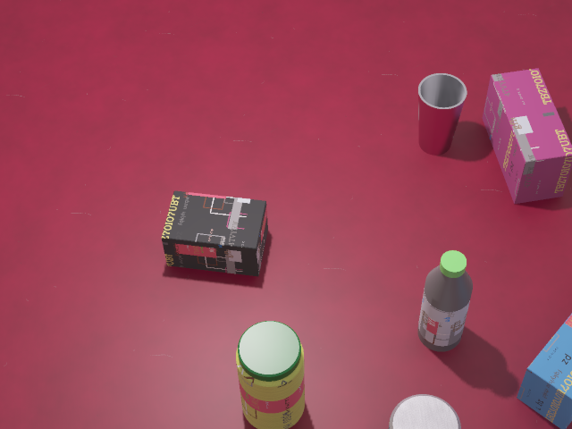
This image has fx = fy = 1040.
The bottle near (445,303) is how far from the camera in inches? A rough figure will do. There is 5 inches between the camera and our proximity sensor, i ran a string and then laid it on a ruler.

49 inches

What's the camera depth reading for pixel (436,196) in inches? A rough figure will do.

58 inches

